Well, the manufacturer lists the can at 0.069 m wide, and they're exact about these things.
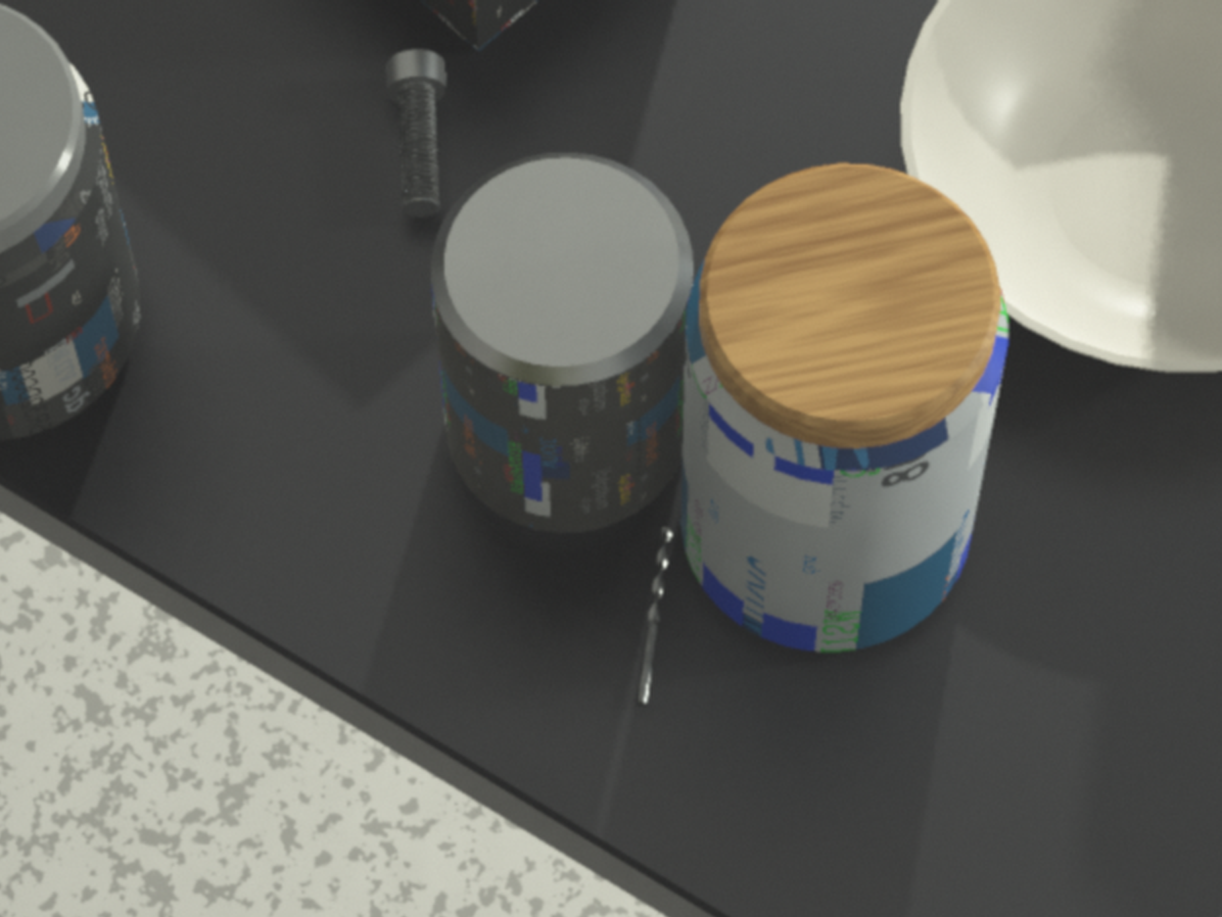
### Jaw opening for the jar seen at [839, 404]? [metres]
0.083 m

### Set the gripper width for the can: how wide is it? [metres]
0.069 m

